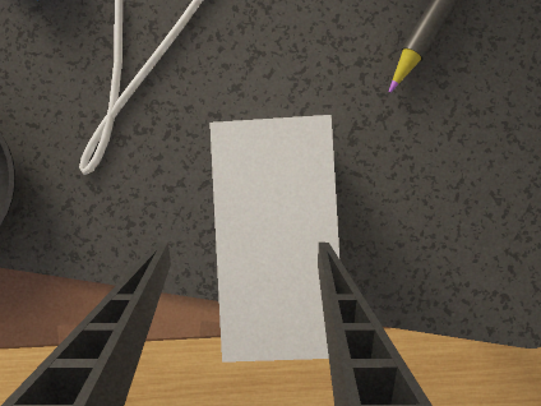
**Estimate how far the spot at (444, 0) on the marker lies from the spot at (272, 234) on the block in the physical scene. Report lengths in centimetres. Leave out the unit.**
15.7

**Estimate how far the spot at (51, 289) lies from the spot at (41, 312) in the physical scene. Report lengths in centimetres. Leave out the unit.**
1.5

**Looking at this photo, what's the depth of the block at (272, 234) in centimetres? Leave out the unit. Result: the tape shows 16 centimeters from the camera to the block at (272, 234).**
16

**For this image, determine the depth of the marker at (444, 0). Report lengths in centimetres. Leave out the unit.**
20.6

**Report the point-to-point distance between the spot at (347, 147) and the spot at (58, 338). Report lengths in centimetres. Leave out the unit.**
19.9

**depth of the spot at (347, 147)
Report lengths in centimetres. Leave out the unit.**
22.7

